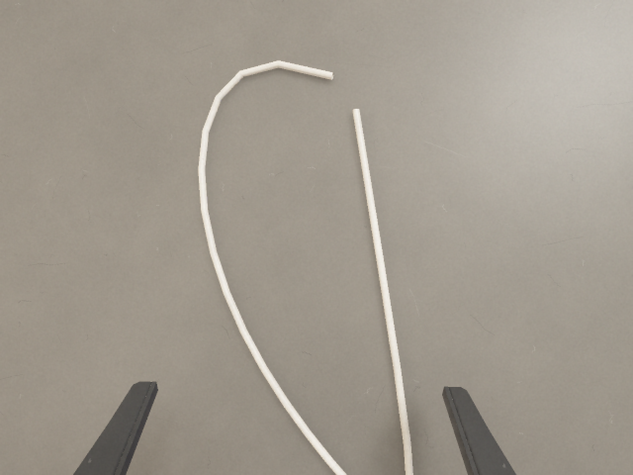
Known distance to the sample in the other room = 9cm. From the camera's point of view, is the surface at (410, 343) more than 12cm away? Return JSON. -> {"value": true}
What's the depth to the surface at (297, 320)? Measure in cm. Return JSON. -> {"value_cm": 19}
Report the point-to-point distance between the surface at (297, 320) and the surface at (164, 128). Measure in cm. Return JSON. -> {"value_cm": 11}
